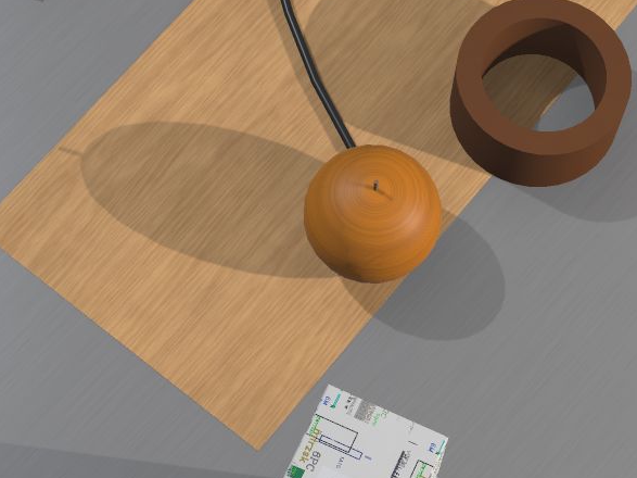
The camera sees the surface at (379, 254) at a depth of 1.118 m.
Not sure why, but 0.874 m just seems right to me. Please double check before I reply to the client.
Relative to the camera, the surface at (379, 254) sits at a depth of 1.118 m.
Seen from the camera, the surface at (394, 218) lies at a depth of 1.114 m.
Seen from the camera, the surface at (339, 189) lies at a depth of 1.12 m.
